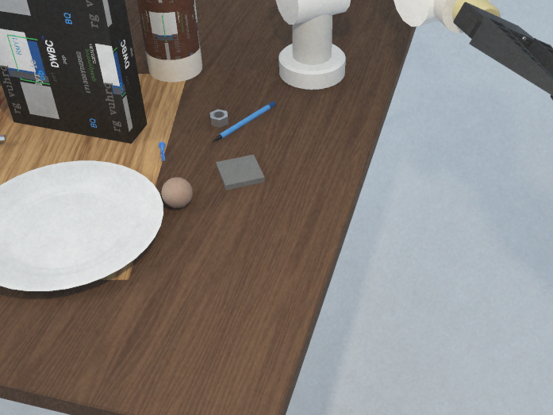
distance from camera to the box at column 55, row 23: 0.98 metres
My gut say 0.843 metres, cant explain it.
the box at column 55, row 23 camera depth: 0.98 metres
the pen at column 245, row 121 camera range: 1.103 metres
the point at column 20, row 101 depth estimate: 1.094 metres
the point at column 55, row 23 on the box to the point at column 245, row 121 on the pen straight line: 0.292 metres
